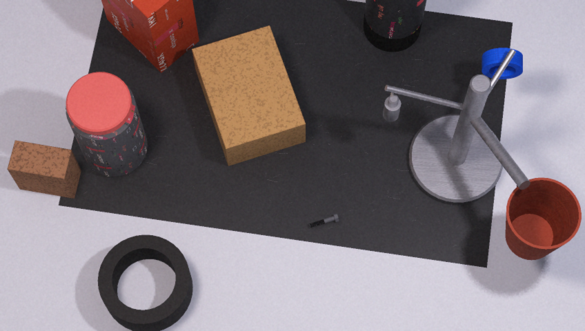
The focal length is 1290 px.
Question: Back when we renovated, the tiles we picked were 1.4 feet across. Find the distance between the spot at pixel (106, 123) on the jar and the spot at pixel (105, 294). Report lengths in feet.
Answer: Approximately 0.7 feet

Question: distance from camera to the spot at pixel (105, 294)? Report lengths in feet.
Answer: Approximately 5 feet

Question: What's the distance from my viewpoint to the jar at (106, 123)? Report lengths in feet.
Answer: Approximately 4.9 feet

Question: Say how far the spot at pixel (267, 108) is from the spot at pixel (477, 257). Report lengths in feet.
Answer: Approximately 1 foot

